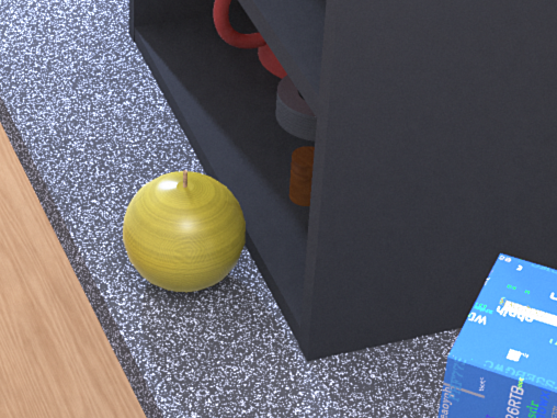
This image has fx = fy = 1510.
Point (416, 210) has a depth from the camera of 784 millimeters.
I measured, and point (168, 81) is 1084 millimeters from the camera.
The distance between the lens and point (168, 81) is 1084 millimeters.
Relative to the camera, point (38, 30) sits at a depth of 1157 millimeters.
